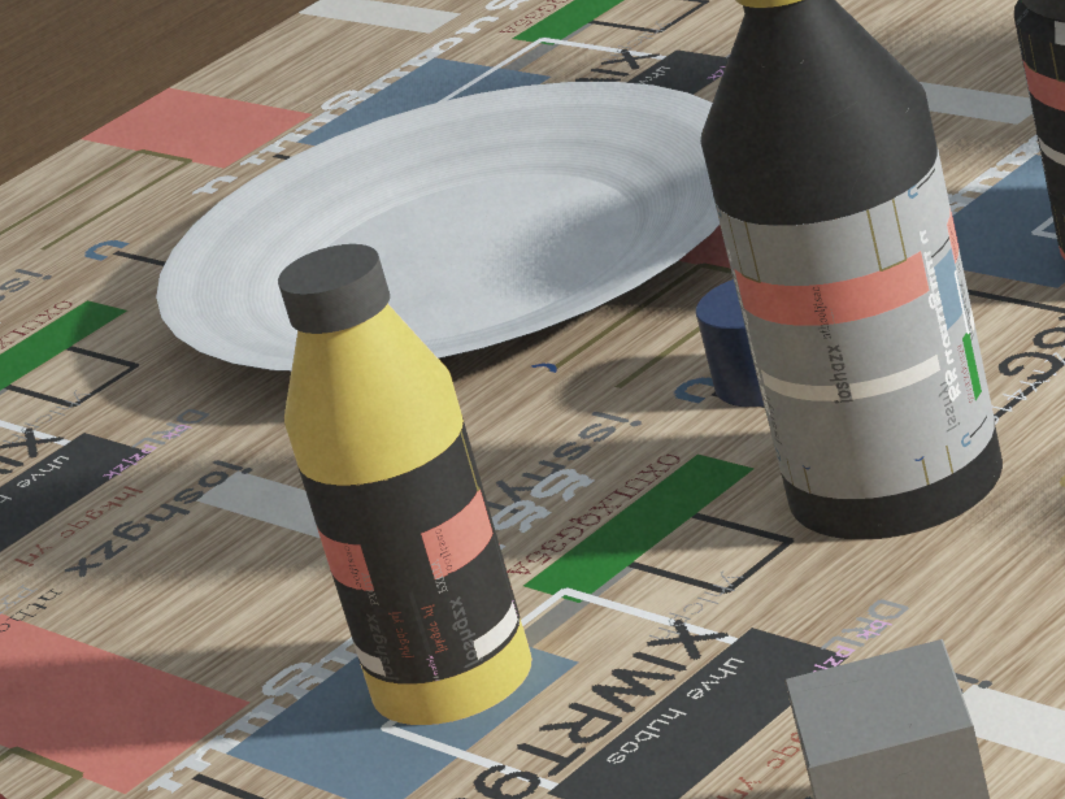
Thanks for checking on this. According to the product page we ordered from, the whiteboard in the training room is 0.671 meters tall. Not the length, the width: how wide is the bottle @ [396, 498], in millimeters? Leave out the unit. 50
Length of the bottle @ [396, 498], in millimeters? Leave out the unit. 148
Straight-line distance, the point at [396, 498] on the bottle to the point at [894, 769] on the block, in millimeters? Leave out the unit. 185
